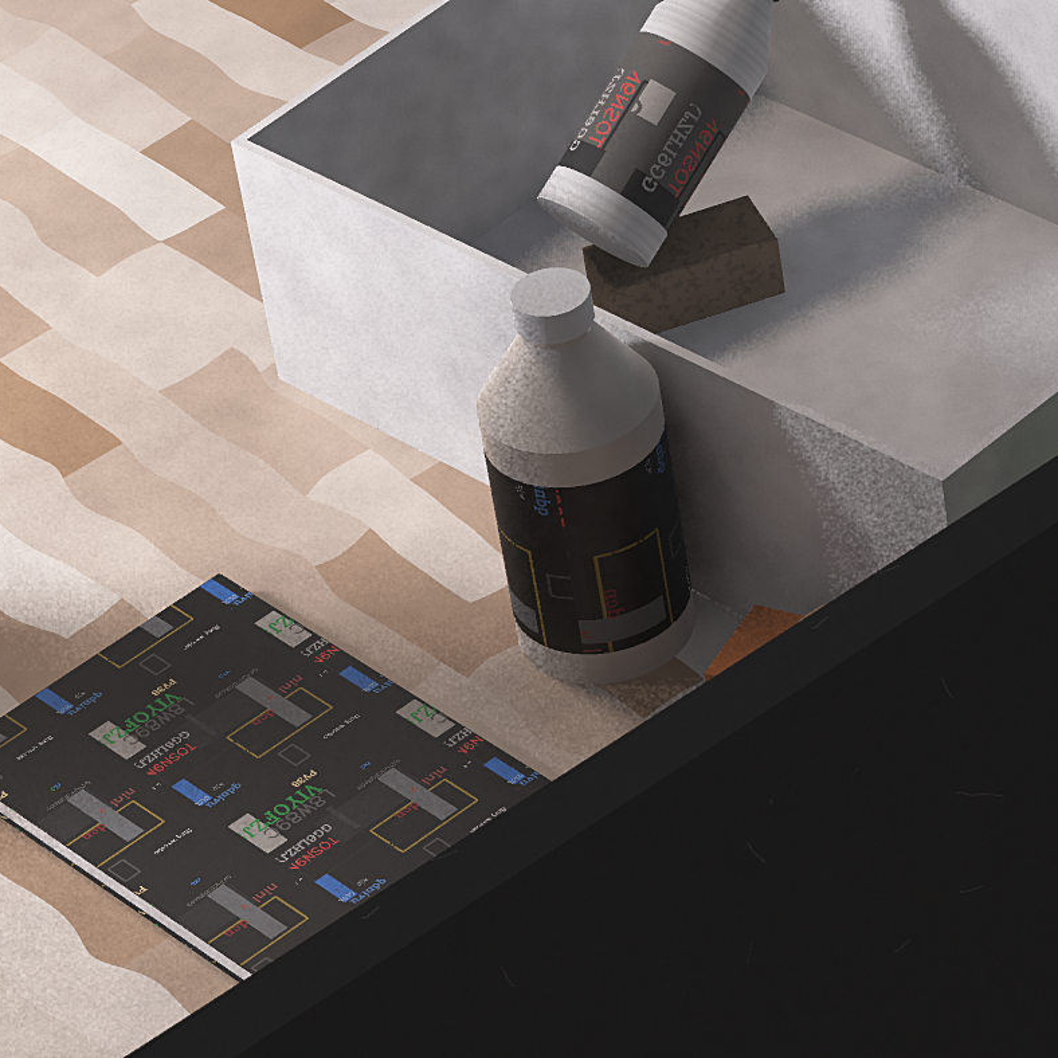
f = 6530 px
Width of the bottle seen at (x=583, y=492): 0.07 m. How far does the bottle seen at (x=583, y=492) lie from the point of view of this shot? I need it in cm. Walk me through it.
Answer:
Real size: about 7.0 cm (your figure)
Opposite edges: (491, 490), (670, 460)
Size in the image = sqrt((670 - 491)^2 + (490 - 460)^2) = 181 px
Depth = focal length * real size / size in the image = 6530 * 7.0 / 181 = 252.5 cm
